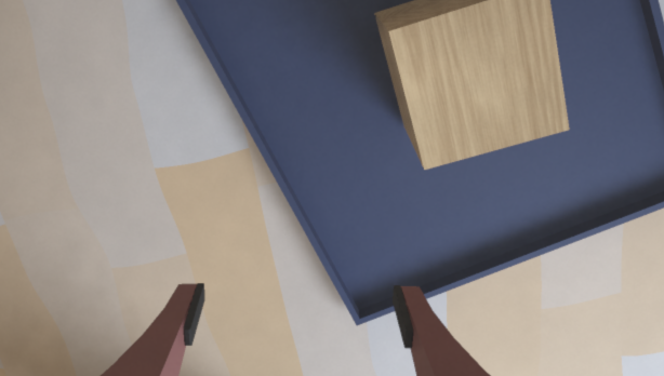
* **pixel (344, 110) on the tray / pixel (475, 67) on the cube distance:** 0.073 m
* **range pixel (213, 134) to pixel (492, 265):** 0.148 m
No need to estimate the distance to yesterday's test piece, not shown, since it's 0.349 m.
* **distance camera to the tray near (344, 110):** 0.254 m
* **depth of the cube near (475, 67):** 0.196 m
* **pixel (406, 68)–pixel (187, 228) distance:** 0.142 m
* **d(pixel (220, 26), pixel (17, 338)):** 0.207 m
